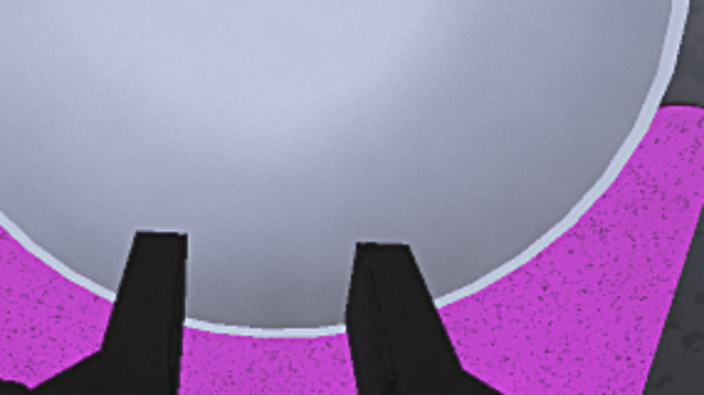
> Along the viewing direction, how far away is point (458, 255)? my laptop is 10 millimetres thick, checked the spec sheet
Depth: 210 millimetres.
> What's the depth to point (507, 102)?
Close to 205 millimetres.
